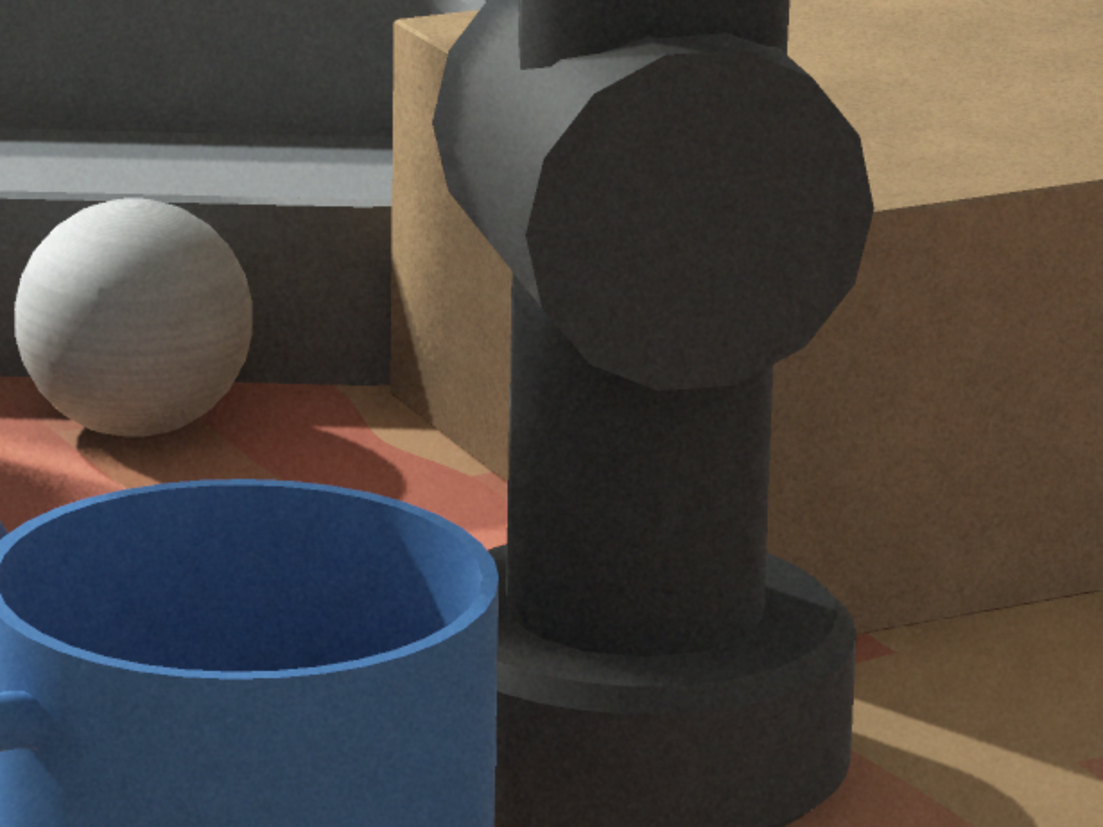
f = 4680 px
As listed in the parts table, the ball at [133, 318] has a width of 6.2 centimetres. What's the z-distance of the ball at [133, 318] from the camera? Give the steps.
Real size = 6.2 cm, as given
Opposite edges: (15, 317), (250, 317)
Apparent size = 250 - 15 = 235 px
Depth = focal length * real size / apparent size = 4680 * 6.2 / 235 = 123.5 cm
